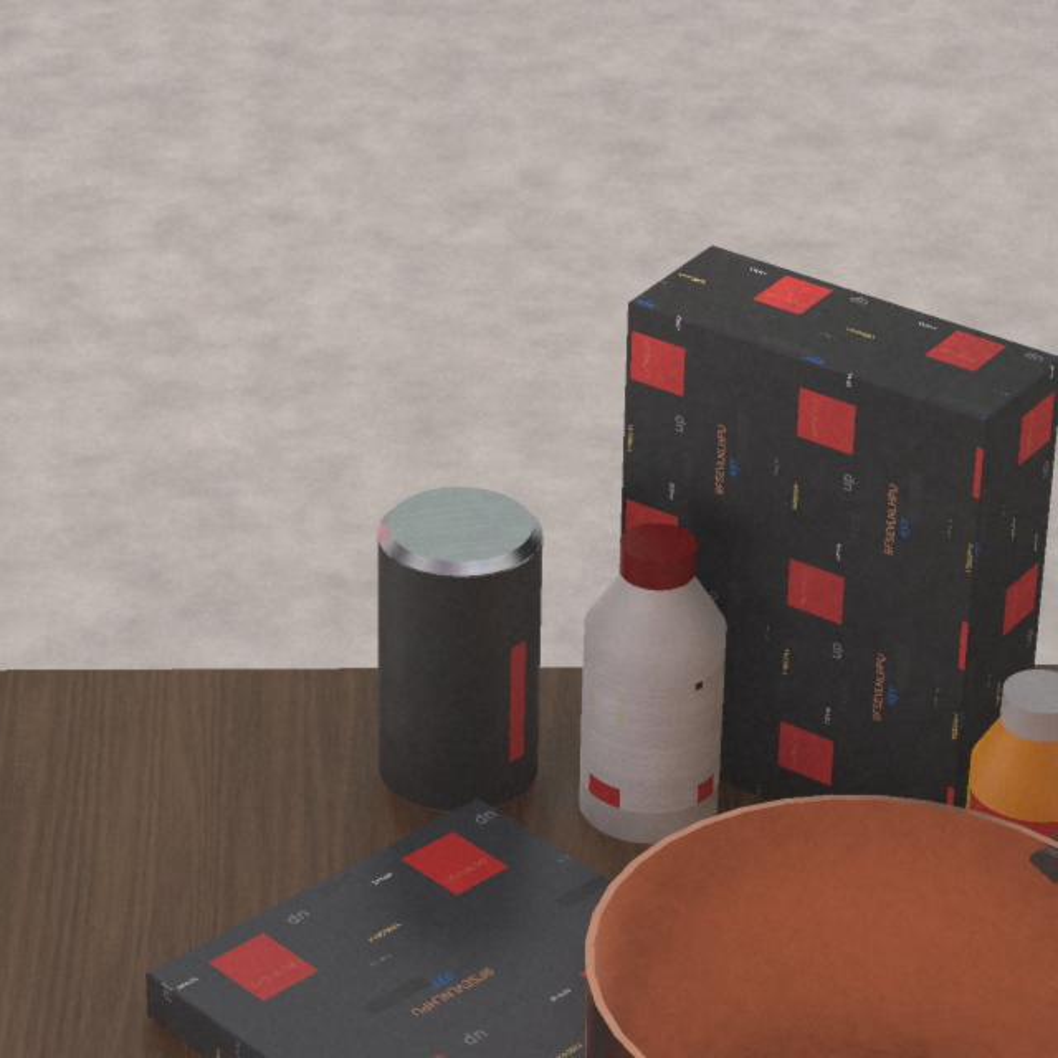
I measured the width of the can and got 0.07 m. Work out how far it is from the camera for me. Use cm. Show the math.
Physical span ≈ 7.0 cm, as given
Opposite edges: (379, 650), (539, 650)
Span in pixels = 539 - 379 = 160 px
Focal length ≈ 4080 px
Depth = focal length × physical span / span in pixels = 4080 × 7.0 / 160 = 178.5 cm
